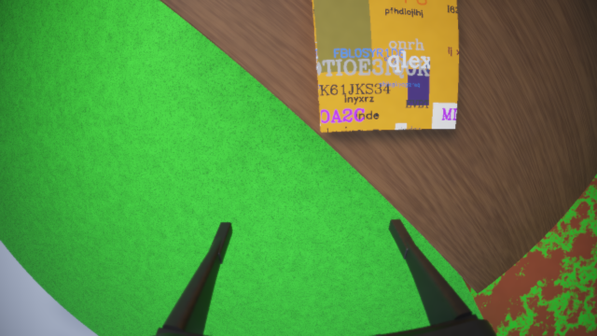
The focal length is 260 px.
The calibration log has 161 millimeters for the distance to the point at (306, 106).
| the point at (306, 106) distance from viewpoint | 161 millimeters |
